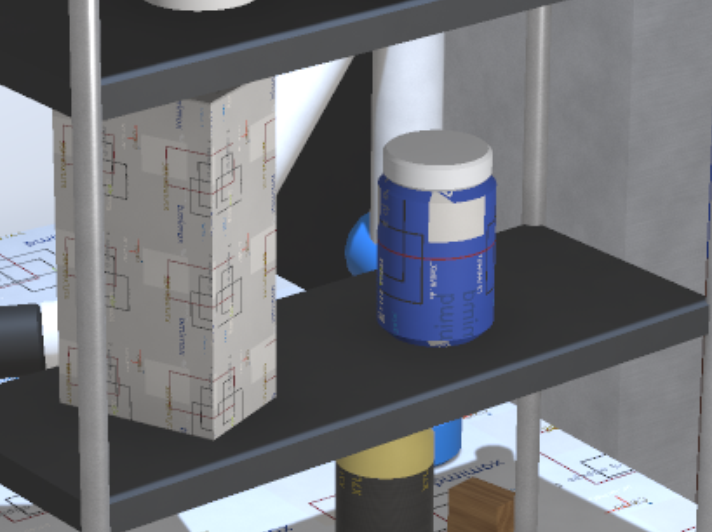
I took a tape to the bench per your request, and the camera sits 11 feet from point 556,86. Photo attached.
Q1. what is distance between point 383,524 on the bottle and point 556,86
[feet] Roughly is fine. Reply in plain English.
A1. 4 feet

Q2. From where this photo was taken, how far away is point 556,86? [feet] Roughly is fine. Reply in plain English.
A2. Based on your figure, 11 feet.

